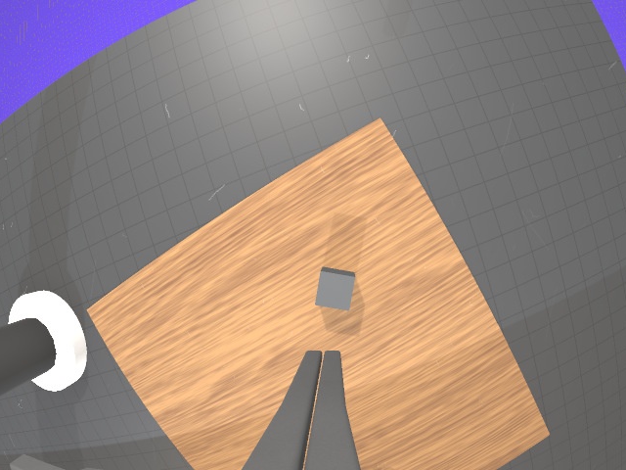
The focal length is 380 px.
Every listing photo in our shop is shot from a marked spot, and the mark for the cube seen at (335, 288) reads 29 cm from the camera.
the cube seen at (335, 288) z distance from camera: 29 cm.
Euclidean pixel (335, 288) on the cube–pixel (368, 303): 4 cm.
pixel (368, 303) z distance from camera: 32 cm.
